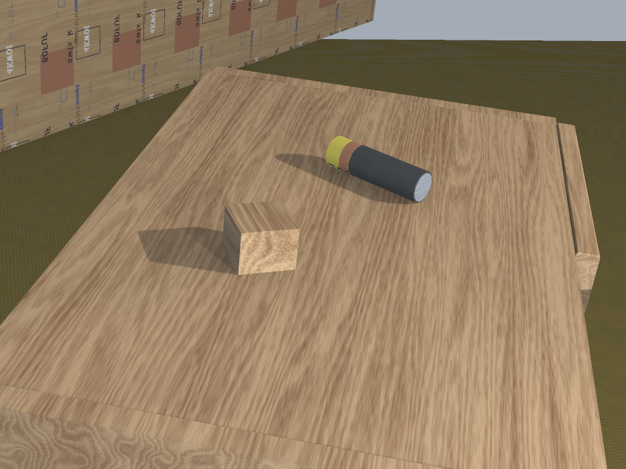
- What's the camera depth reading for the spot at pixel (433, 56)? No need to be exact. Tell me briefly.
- Measured from the camera, the spot at pixel (433, 56) is 524 centimetres away.
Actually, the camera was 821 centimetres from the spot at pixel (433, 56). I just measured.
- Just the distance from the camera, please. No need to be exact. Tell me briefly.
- In camera coordinates, the spot at pixel (433, 56) has a depth of 821 centimetres.
